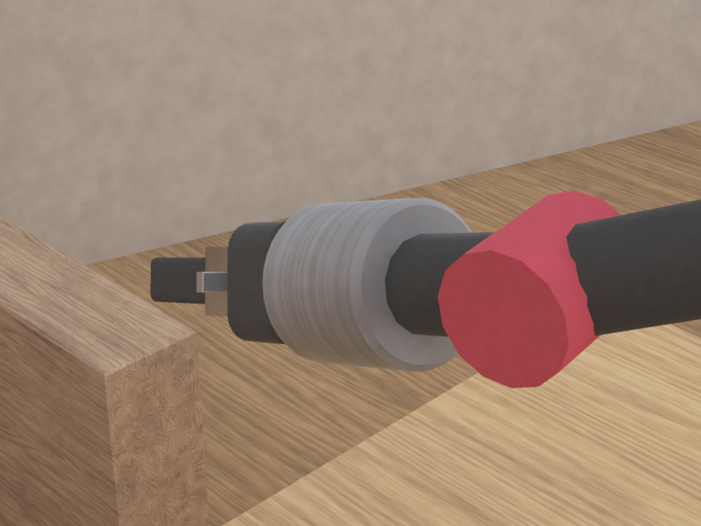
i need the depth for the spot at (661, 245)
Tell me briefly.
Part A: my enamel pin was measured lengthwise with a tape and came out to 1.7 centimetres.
It's roughly 50 centimetres from the lens.
